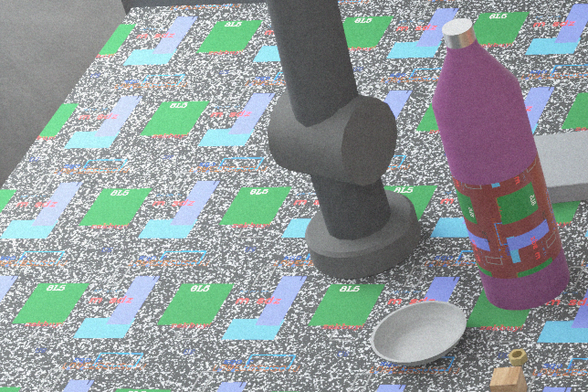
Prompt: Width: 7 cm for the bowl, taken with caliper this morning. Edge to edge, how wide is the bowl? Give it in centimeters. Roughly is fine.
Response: 7 cm

